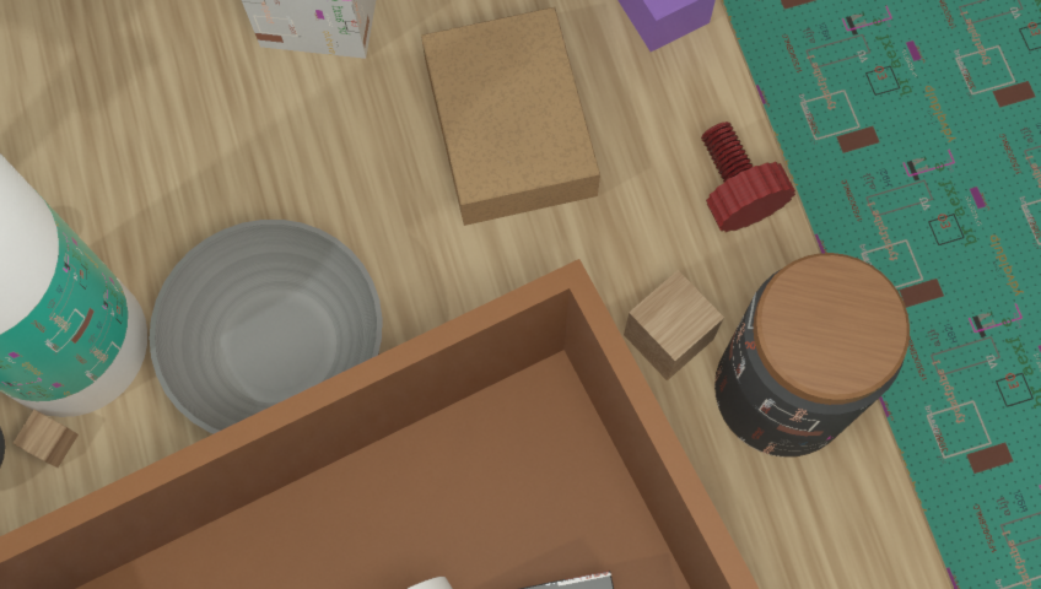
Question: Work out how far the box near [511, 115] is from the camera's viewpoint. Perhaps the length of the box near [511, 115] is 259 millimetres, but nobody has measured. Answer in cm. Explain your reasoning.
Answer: Physical span ~ 11.5 cm
Edges: (490, 21), (534, 209)
Span in the image = sqrt((534 - 490)**2 + (209 - 21)**2) = 193 px
Focal length ~ 1360 px
Depth = focal length * physical span / span in the image = 1360 * 11.5 / 193 = 81.0 cm
